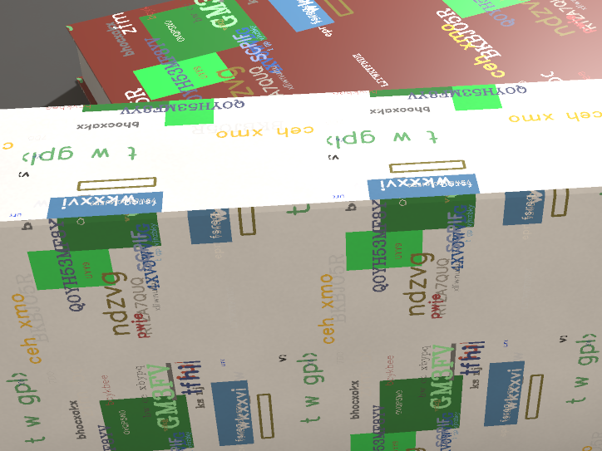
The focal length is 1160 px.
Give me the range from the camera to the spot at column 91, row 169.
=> It's about 22.5 cm away.
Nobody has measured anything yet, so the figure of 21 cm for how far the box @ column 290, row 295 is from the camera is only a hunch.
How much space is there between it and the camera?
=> It's roughly 22.8 cm from the lens.
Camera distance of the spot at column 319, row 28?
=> Around 39.7 cm.
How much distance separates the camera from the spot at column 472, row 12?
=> I'd estimate 40.2 cm.
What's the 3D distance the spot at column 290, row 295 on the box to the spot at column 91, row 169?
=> Around 4.5 cm, point to point.
